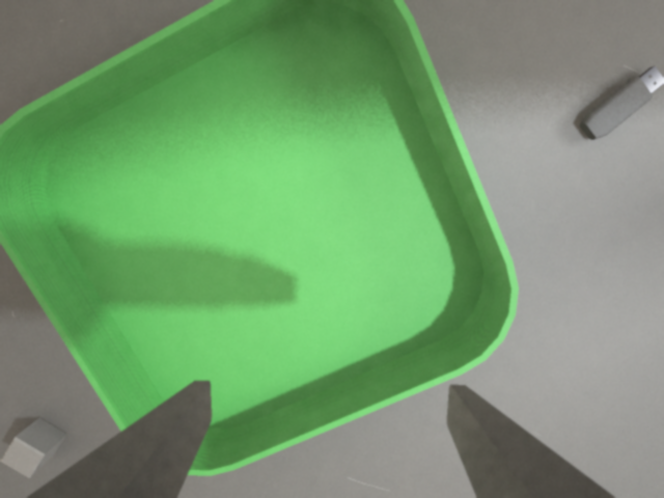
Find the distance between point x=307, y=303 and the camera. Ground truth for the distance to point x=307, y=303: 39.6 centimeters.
39.6 centimeters
